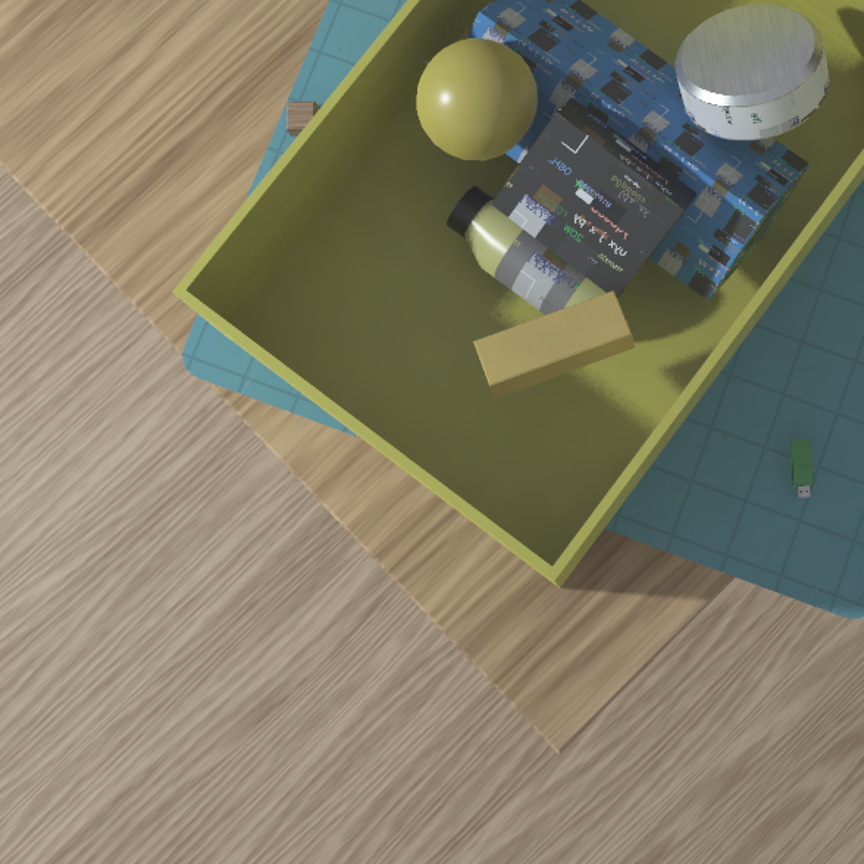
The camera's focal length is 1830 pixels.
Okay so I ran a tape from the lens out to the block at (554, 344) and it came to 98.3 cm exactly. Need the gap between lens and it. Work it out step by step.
Depth = 98.3 cm, as given
No estimate is needed, so the answer is 98.3 cm.
